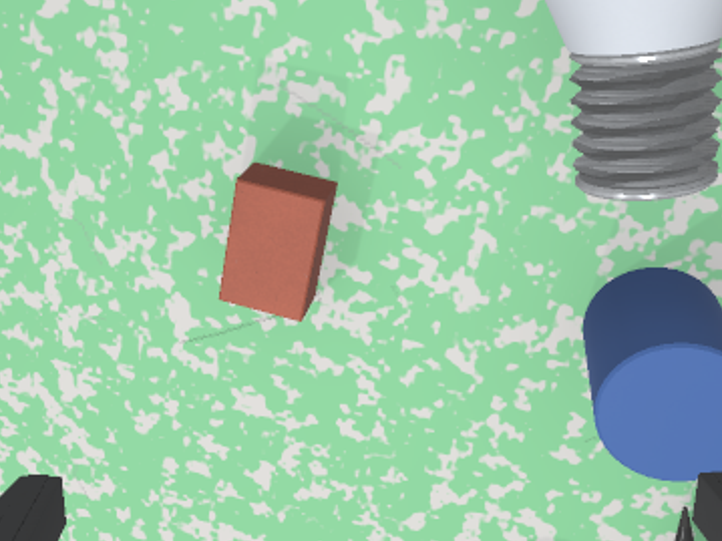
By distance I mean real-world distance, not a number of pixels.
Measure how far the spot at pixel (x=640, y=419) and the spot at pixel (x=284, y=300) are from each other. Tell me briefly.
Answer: Just about 8 centimetres.
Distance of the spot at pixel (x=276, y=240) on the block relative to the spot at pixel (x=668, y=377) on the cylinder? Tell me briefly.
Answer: 8.6 centimetres or so.
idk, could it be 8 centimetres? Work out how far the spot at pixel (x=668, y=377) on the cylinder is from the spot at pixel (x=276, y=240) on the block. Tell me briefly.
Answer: Somewhere around 8.6 centimetres.
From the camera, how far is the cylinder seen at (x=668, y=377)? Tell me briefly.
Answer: Close to 16.6 centimetres.
